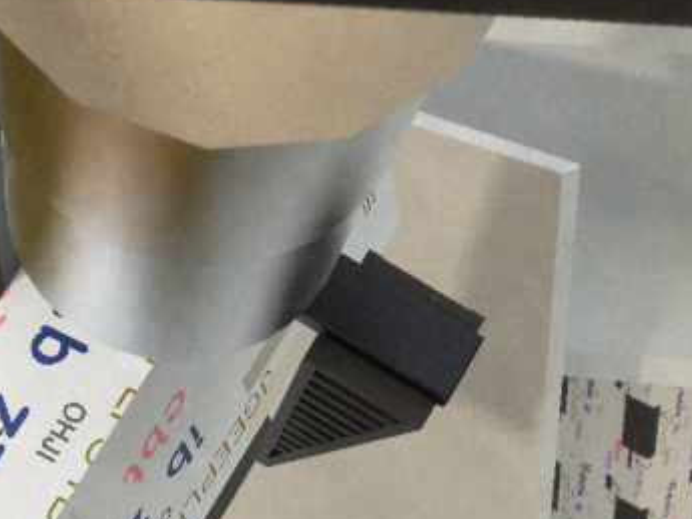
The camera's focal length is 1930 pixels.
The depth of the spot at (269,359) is 46.8 centimetres.
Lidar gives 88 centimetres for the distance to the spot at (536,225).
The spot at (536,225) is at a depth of 88 centimetres.
